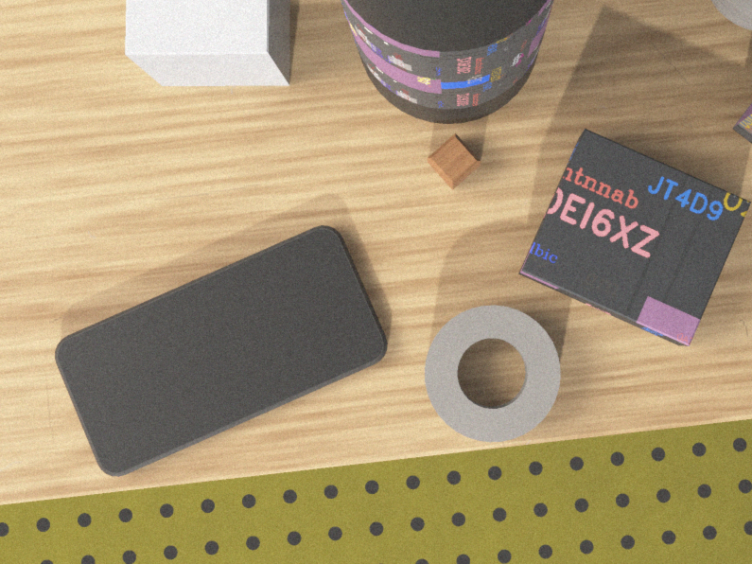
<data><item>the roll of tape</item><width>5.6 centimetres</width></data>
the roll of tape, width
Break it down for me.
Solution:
Physical size ~ 5.6 cm (as stated)
No estimate is needed, so the answer is 5.6 cm.
